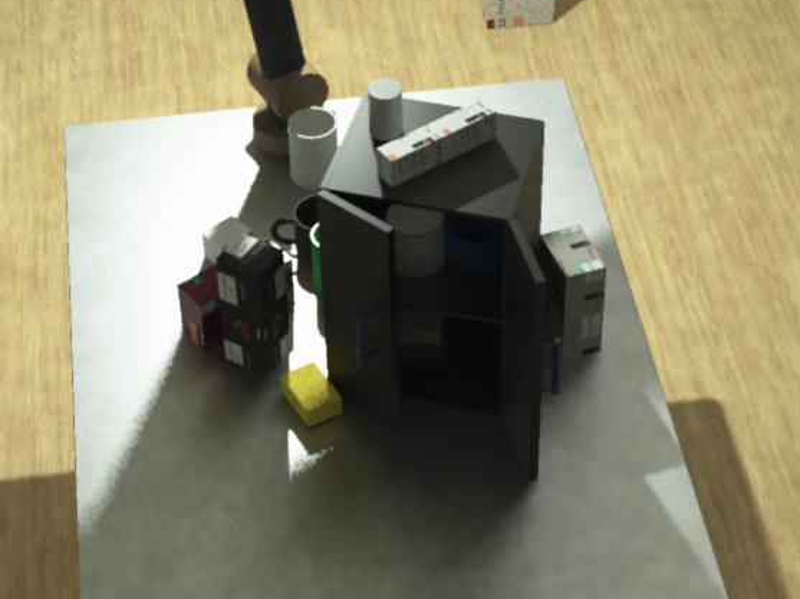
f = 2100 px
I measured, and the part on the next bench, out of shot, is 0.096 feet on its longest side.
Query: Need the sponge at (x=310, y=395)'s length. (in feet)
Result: 0.3
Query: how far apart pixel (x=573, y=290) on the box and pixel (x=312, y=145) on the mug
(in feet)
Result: 1.8
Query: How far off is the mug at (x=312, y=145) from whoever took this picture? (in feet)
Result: 11
